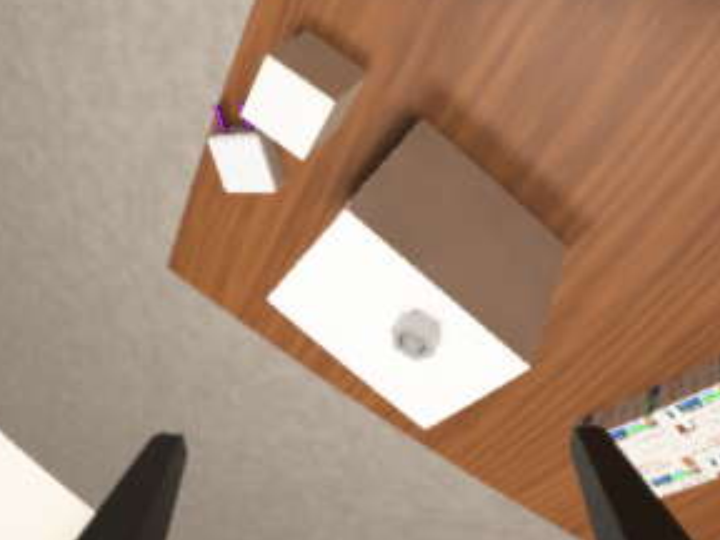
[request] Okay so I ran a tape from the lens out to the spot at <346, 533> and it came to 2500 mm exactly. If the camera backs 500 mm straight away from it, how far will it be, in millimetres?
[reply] 3000 mm
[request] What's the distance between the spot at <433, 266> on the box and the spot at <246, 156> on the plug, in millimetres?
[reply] about 145 mm
